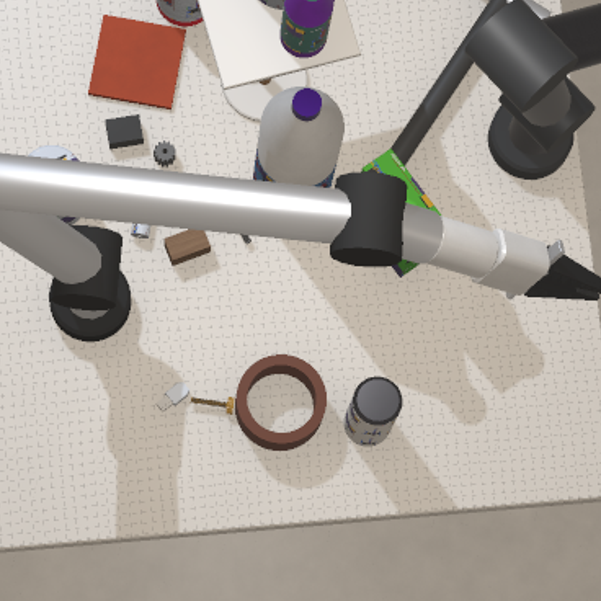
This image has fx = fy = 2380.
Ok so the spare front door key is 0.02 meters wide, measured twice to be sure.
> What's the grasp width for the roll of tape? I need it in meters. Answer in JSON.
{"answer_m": 0.1}
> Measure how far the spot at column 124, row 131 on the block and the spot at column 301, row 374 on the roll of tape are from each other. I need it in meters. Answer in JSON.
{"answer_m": 0.34}
